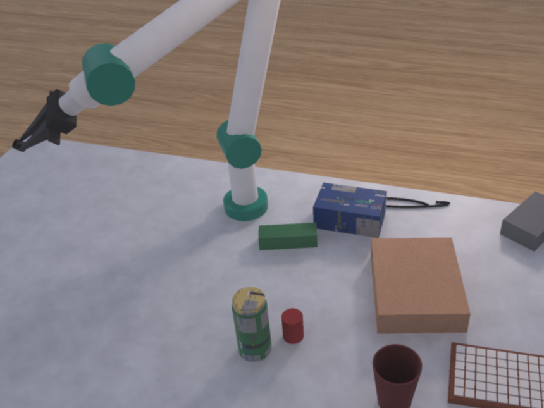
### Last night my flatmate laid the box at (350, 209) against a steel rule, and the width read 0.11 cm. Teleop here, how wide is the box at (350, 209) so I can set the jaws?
That 0.11 cm doesn't fit this picture. I'd estimate 0.11 m.

